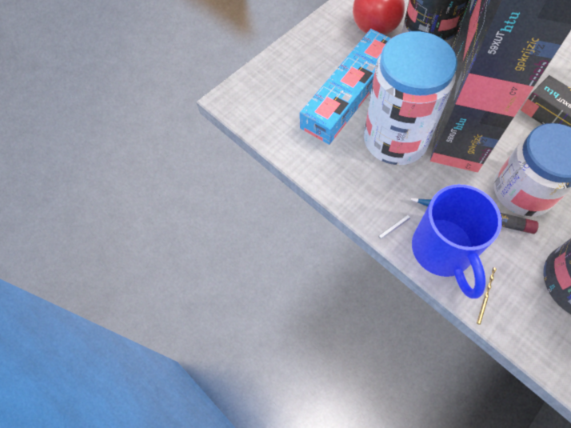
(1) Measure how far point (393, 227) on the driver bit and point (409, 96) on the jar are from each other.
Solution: 15.5 cm
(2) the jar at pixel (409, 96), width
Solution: 7.9 cm
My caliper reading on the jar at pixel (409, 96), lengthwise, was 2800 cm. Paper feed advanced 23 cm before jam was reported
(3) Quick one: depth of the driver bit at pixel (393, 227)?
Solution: 52.4 cm
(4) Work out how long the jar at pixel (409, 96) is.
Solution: About 15.9 cm, going by the photo. Is 2800 cm a typo?
